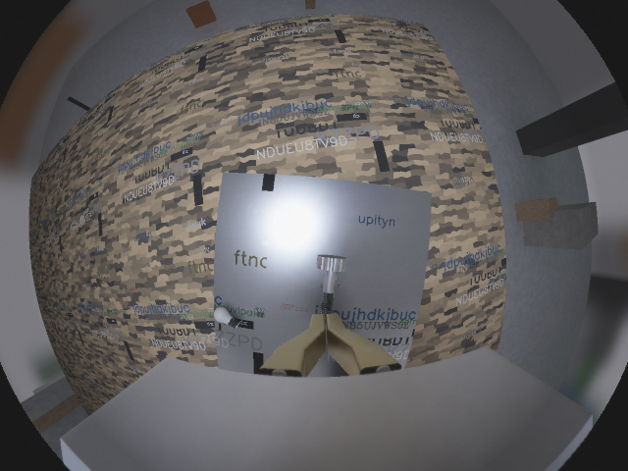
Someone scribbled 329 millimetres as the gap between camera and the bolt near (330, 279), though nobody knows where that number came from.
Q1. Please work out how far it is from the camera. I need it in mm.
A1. 255

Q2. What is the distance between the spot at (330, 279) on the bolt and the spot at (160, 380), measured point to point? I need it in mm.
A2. 225

